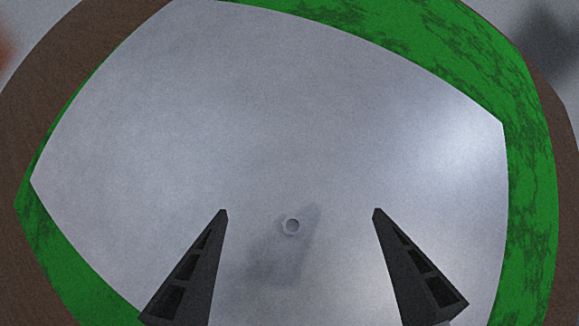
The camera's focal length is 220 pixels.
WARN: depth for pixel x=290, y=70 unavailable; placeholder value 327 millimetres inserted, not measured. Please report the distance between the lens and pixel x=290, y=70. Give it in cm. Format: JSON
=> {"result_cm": 24.6}
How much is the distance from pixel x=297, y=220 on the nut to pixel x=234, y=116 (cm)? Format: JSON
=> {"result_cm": 12.1}
